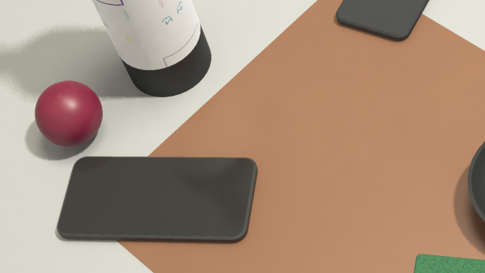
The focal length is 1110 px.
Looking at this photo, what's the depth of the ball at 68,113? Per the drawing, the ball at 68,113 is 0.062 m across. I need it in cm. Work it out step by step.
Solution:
Actual span ≈ 6.2 cm, as given
Opposite edges: (34, 113), (102, 113)
Span in pixels = 102 - 34 = 68 px
Distance from the camera = focal length * actual span / span in pixels = 1110 * 6.2 / 68 = 101.2 cm
